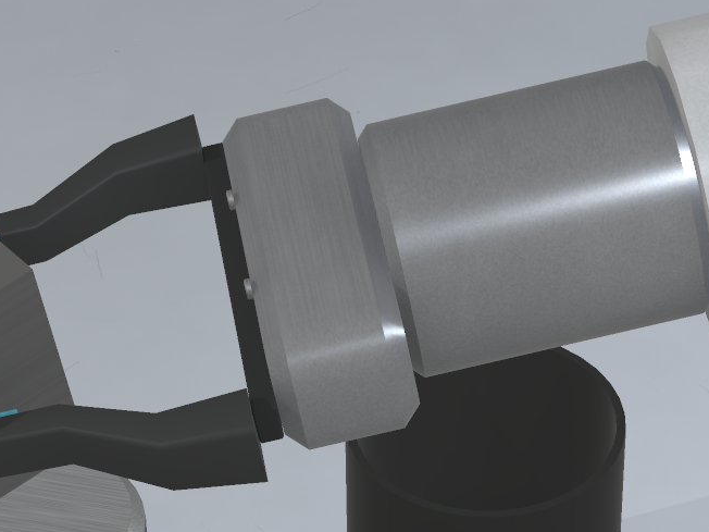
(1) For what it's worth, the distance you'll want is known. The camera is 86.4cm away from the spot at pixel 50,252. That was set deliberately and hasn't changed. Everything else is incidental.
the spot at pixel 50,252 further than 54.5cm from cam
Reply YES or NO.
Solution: YES
